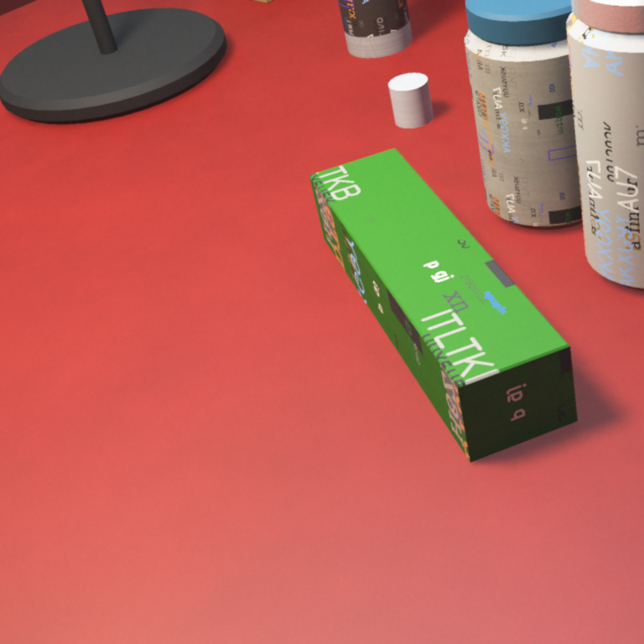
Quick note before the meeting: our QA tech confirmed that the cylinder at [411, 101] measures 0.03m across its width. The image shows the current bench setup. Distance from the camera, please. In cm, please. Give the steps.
True size ≈ 3.0 cm (as stated)
Endpoints: (391, 104), (430, 97)
Apparent size = √((430 − 391)² + (104 − 97)²) = 40 px
Focal length ≈ 1170 px
Depth = focal length × true size ÷ apparent size = 1170 × 3.0 ÷ 40 = 87.8 cm
